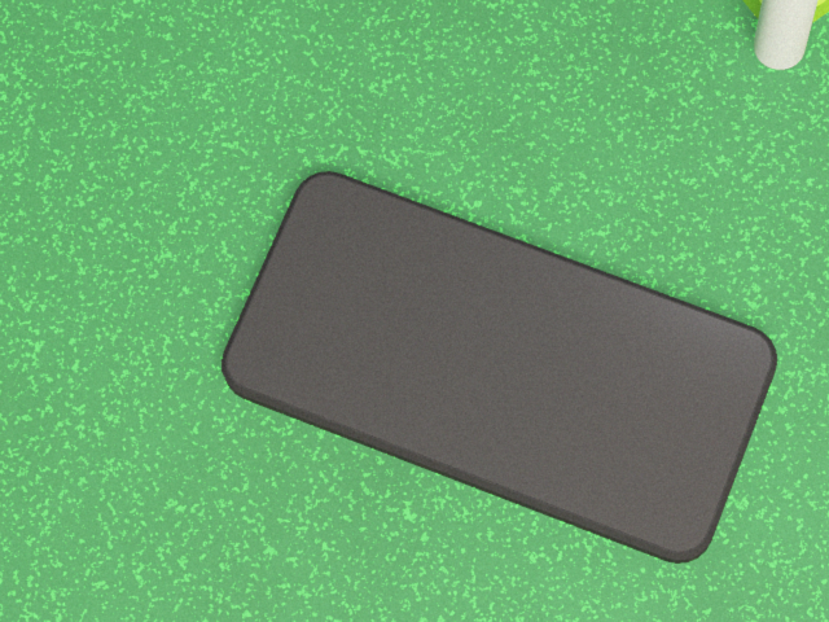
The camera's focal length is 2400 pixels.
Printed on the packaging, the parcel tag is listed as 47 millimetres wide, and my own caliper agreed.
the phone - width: 70 millimetres.
